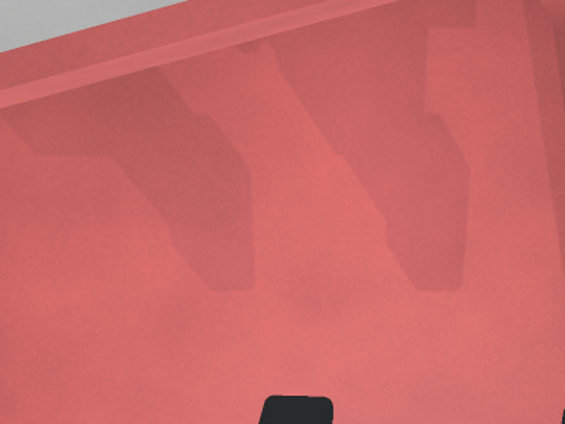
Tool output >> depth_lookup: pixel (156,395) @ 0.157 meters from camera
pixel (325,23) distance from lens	0.134 meters
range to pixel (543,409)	0.148 meters
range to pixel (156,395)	0.157 meters
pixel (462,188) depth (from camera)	0.138 meters
